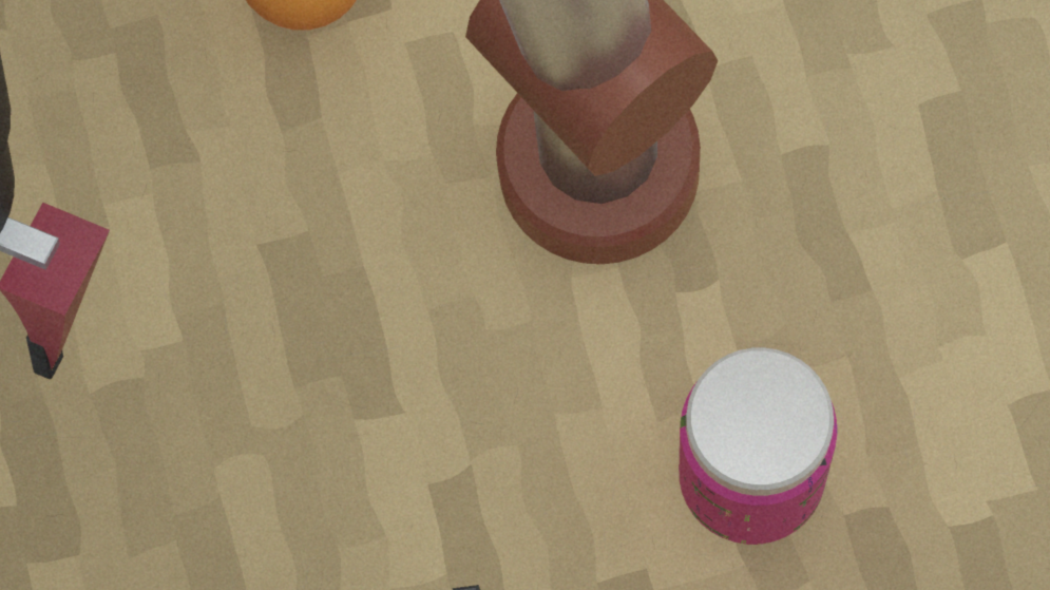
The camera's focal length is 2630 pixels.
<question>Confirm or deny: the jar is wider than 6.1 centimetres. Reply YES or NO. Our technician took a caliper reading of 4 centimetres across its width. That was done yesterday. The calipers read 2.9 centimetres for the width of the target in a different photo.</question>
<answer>NO.</answer>
